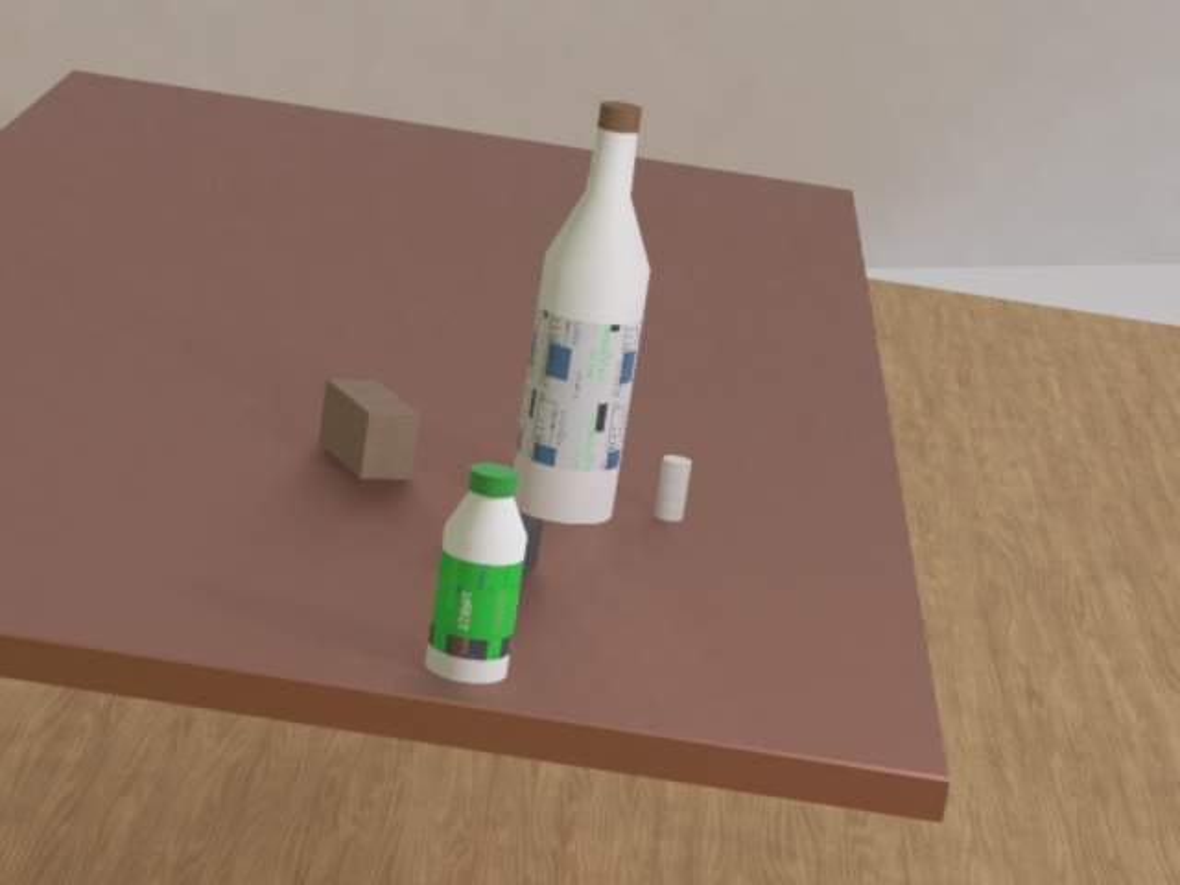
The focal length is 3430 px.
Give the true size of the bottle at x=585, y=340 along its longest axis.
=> 0.3 meters
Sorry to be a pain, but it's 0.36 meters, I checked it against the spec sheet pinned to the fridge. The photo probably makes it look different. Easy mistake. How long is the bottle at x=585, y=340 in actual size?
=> 0.36 meters
